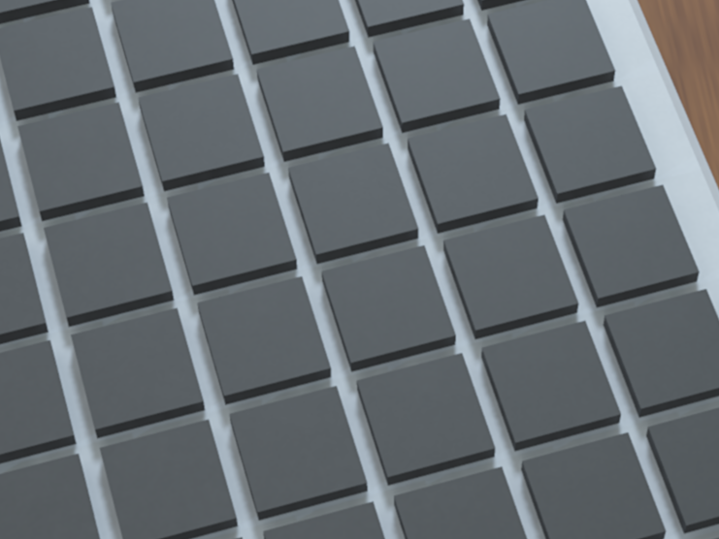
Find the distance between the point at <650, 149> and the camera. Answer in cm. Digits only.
35.4
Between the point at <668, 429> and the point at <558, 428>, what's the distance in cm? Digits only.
1.6
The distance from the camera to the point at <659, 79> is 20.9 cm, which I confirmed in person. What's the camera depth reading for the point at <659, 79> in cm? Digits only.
20.9
